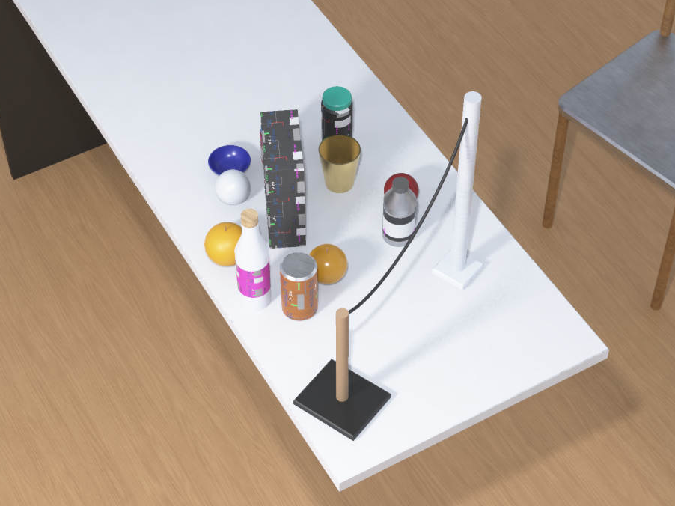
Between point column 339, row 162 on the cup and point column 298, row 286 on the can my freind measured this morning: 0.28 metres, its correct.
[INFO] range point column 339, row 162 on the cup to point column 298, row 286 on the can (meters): 0.28
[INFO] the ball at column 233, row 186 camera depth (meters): 2.13
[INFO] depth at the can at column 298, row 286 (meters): 1.97
